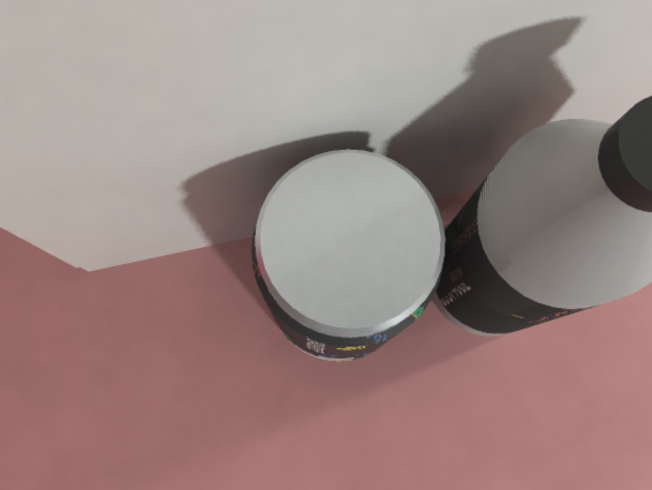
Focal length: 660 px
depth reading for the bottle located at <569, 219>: 207 millimeters
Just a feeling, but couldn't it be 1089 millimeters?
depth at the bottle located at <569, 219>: 207 millimeters
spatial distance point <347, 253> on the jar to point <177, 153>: 70 millimeters
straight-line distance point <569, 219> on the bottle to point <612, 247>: 16 millimeters
